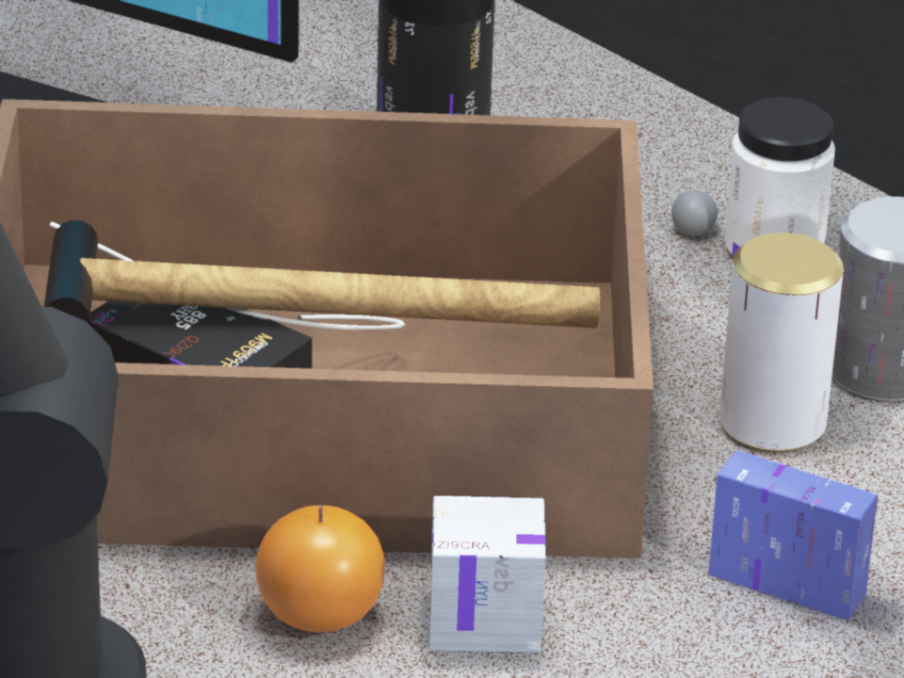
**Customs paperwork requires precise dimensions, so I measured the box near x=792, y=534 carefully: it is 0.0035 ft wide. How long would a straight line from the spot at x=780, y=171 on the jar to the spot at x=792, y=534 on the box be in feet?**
Somewhere around 1.1 ft.

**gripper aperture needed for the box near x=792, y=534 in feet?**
0.0035 ft can't be right. It looks like about 0.3 ft.

